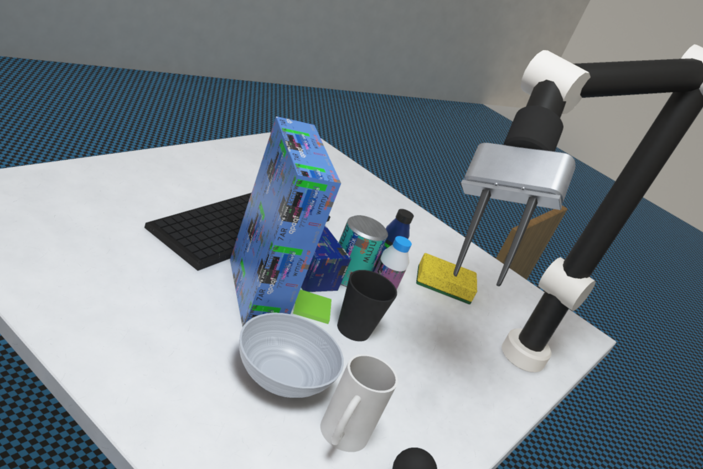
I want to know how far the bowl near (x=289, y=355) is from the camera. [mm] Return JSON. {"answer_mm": 1035}
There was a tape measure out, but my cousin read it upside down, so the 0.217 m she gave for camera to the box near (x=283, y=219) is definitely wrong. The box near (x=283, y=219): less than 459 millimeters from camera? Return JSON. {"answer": false}
